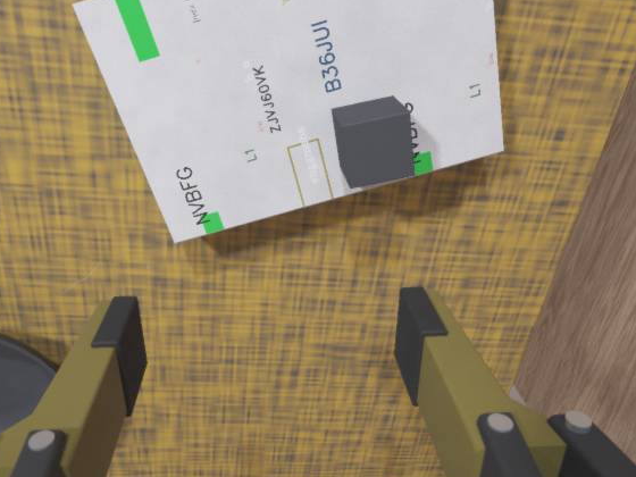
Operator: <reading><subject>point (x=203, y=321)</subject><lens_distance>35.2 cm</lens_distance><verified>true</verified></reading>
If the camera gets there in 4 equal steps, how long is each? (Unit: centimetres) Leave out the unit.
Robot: 8.8
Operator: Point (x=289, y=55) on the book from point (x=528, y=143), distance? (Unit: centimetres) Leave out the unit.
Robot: 15.7
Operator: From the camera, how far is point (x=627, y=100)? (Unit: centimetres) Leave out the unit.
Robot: 82.4
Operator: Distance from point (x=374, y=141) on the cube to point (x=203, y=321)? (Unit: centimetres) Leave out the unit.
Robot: 17.8
